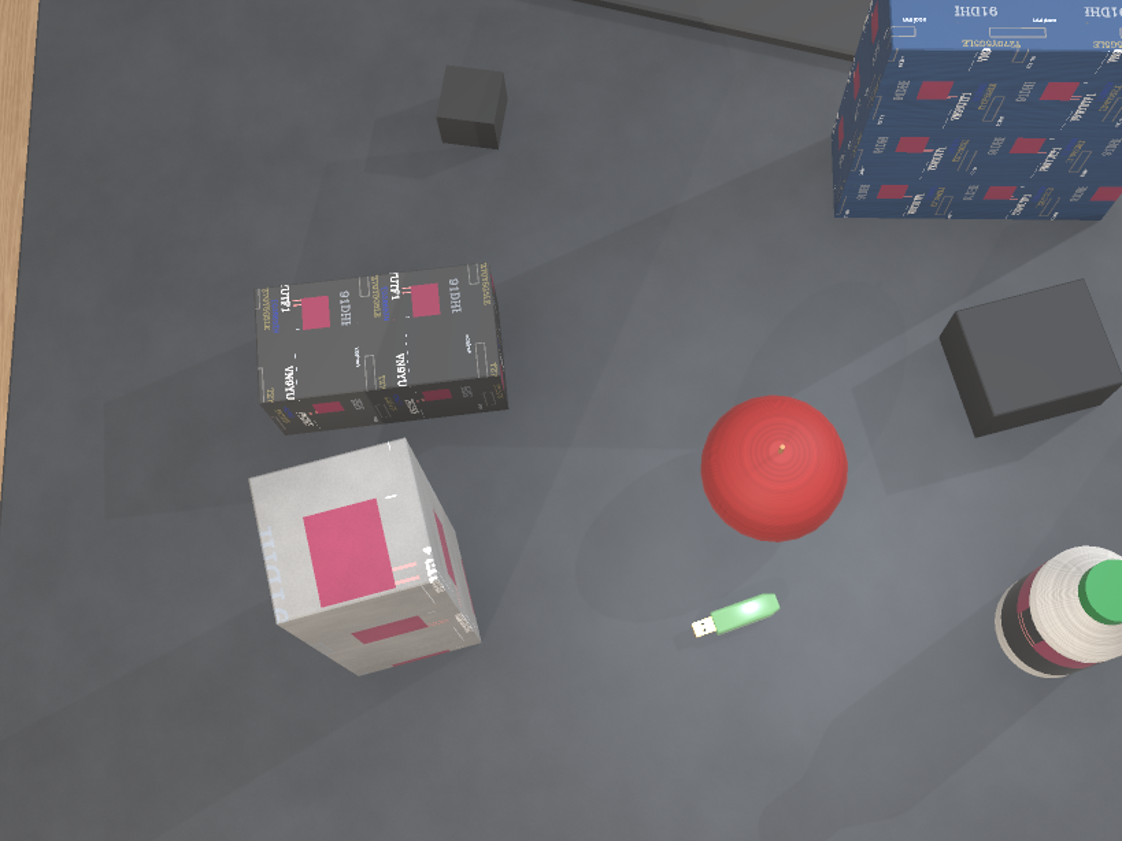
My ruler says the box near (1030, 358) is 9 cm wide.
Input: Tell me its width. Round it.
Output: 9 cm.
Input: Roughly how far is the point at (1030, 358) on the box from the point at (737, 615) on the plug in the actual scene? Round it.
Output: 23 cm.
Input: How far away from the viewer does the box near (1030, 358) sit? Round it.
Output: 87 cm.
